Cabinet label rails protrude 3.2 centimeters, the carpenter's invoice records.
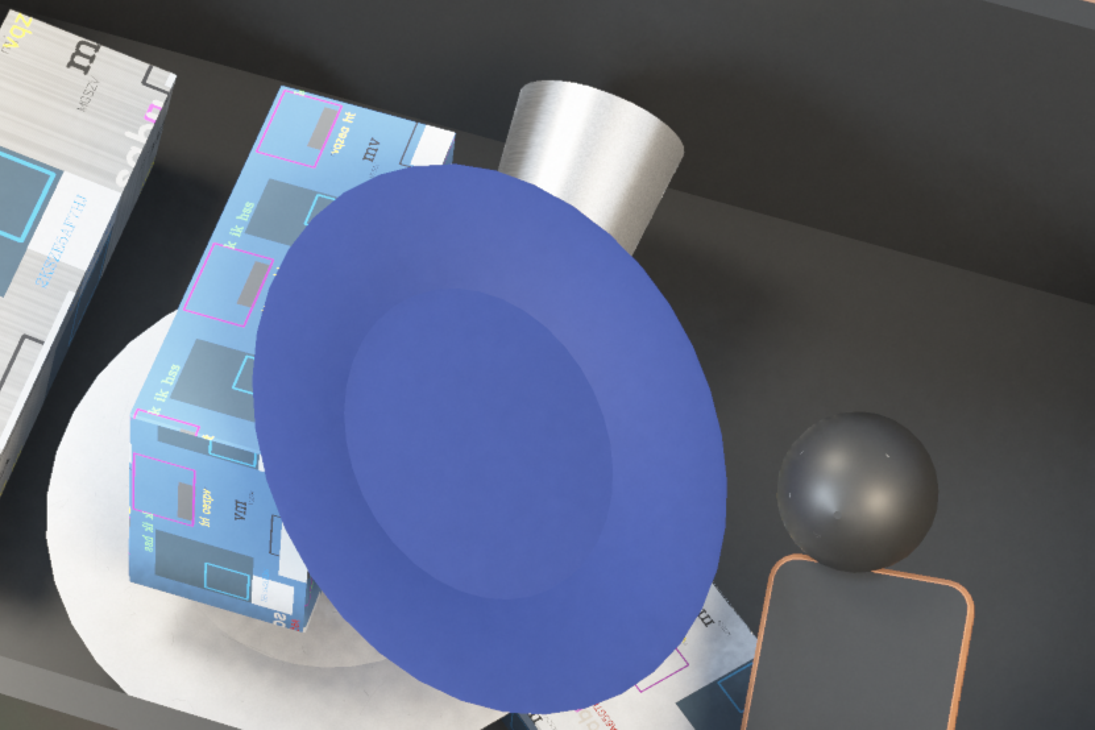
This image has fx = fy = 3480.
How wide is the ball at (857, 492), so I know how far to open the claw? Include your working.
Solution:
Distance ≈ 121.5 cm
Endpoints: (801, 435), (914, 548)
Size in pixels = sqrt((914 - 801)^2 + (548 - 435)^2) = 160 px
True size = distance * size in pixels / focal length = 121.5 * 160 / 3480 = 5.6 cm
